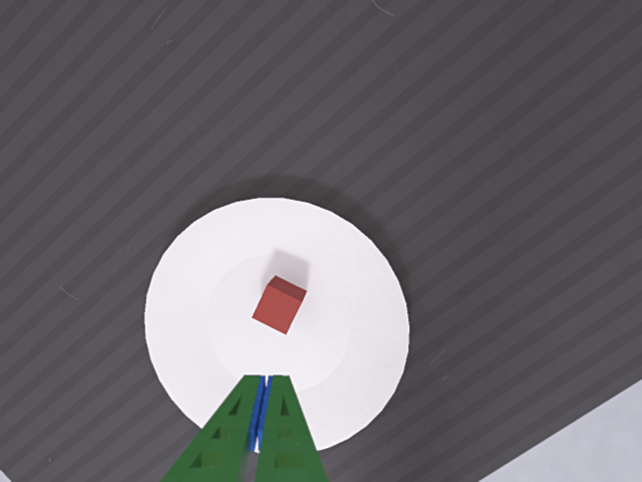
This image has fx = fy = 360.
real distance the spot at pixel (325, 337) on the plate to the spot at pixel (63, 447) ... 29.1 centimetres
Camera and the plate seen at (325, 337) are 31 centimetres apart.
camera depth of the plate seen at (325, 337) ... 31 centimetres
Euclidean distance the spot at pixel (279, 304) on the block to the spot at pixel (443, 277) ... 13.7 centimetres
